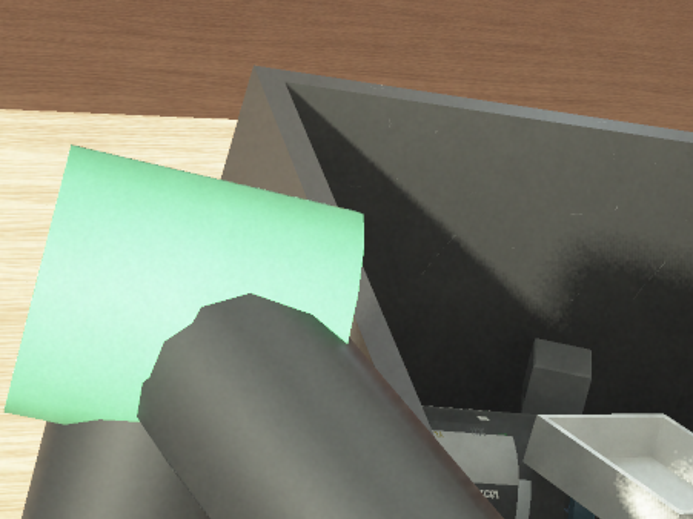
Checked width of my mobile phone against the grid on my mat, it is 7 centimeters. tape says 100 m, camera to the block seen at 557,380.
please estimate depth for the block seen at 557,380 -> I think there's been a mix-up: it looks like 104.8 centimeters, not 100 m.
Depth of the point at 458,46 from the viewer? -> 325.5 centimeters
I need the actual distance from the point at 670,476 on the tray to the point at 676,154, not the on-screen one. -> 16.6 centimeters
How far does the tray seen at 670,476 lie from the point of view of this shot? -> 102.3 centimeters
